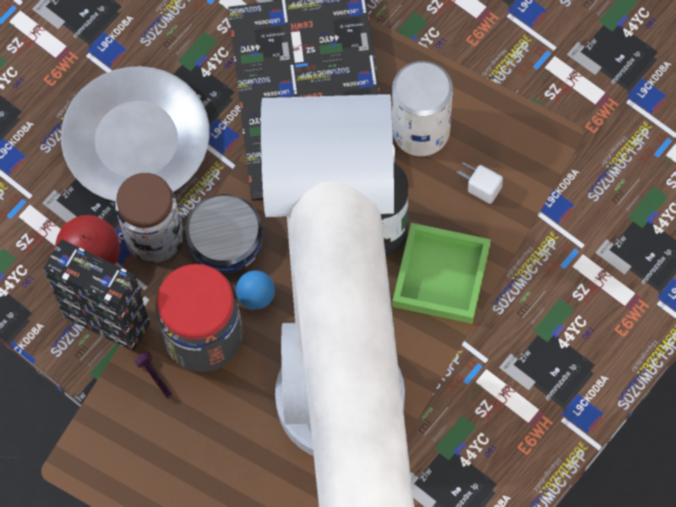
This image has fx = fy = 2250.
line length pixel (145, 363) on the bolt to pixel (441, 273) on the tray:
0.3 m
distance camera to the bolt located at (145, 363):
2.5 m
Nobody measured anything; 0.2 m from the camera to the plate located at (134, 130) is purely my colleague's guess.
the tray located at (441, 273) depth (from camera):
2.5 m
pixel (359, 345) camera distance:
2 m
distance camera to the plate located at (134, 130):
2.6 m
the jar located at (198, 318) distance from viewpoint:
2.4 m
